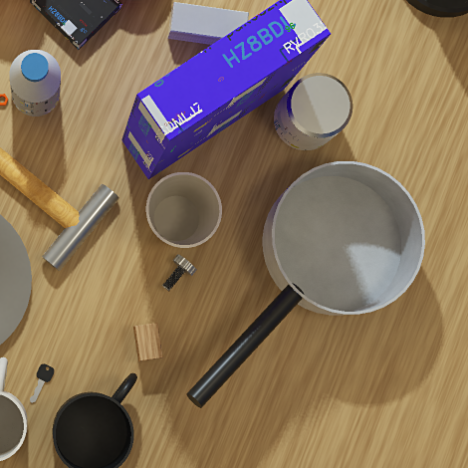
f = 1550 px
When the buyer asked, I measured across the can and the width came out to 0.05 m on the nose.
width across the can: 0.05 m
